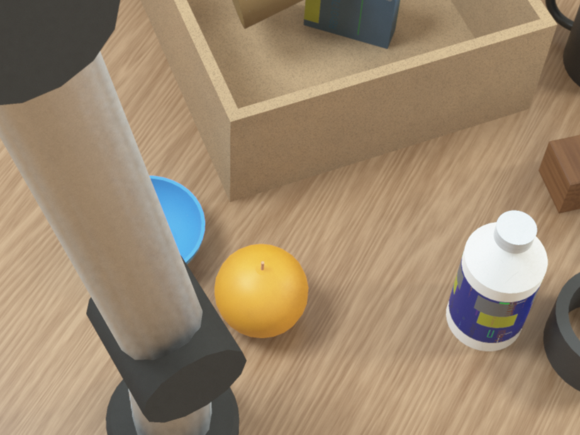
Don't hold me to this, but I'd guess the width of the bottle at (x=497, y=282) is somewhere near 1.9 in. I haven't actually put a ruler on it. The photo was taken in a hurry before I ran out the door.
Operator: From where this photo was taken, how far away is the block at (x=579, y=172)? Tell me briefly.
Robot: The block at (x=579, y=172) is at a depth of 42.5 in.
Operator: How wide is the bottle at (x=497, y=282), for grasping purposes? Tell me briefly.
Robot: In reality, the bottle at (x=497, y=282) is 2.4 in wide.
